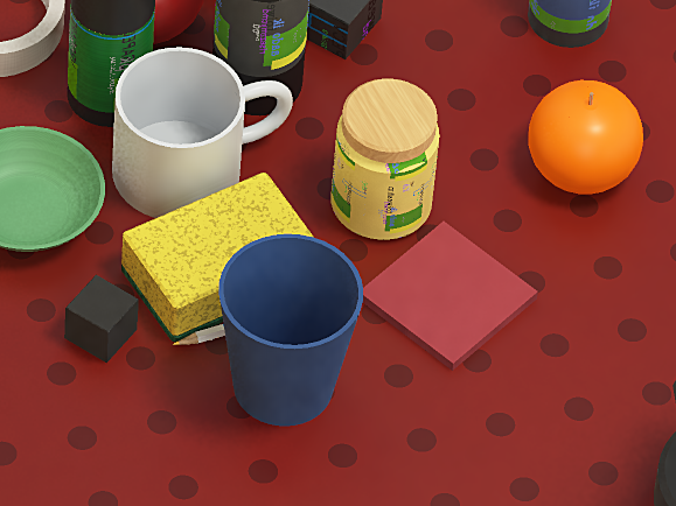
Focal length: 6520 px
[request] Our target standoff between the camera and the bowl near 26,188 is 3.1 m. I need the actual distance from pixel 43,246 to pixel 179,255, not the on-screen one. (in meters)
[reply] 0.1 m
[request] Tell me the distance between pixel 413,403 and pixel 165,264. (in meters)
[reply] 0.2 m
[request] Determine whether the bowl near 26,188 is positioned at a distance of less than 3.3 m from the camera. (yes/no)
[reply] no
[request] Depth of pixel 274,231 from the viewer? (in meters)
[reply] 4.1 m
